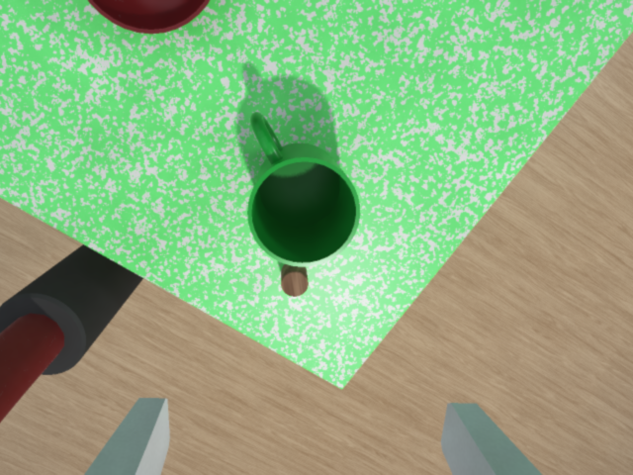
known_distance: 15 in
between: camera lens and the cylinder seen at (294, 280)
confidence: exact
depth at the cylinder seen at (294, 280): 15 in
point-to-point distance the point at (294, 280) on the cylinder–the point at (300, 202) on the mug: 3 in
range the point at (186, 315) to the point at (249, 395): 12 in
